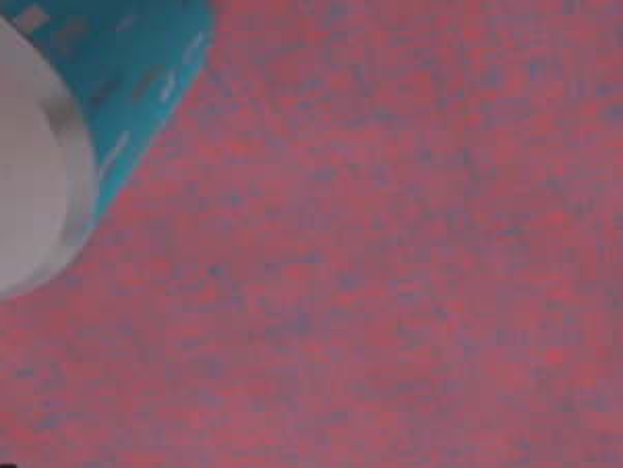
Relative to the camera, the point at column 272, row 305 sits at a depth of 31.2 centimetres.
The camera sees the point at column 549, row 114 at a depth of 25.8 centimetres.
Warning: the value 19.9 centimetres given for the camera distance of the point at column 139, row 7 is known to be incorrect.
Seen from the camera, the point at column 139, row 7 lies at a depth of 19.8 centimetres.
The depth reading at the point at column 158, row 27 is 20.6 centimetres.
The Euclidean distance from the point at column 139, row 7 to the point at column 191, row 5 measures 3.5 centimetres.
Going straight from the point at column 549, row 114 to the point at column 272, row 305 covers 12.5 centimetres.
